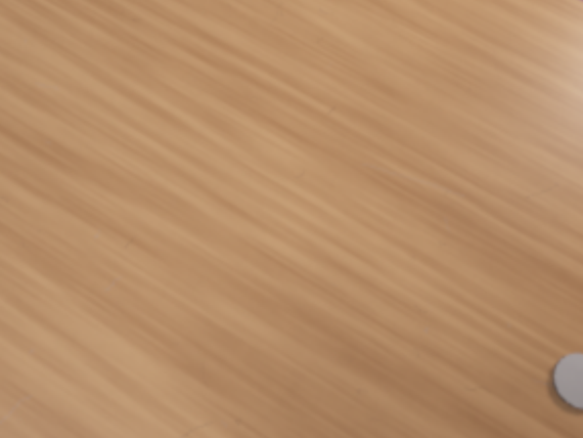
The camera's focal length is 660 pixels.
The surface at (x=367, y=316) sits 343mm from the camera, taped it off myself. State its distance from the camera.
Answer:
It's 343mm away.
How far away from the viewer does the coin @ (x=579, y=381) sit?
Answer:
Depth: 343mm.
